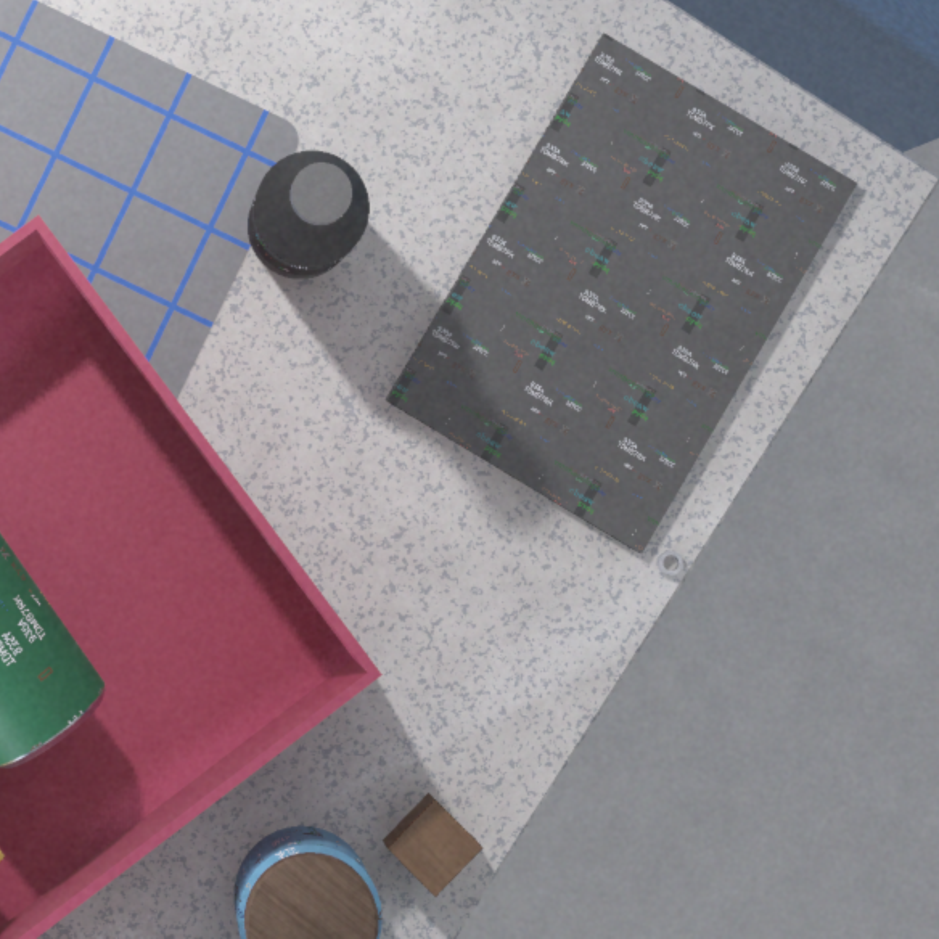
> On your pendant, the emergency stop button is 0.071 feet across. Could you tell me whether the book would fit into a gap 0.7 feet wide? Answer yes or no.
Yes.
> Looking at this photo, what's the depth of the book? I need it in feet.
5.9 feet.
